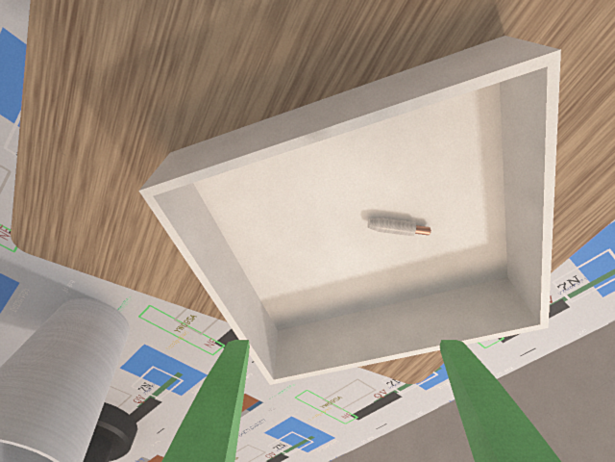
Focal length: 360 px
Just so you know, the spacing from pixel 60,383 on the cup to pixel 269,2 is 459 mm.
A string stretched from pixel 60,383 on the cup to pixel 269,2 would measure 459 mm.
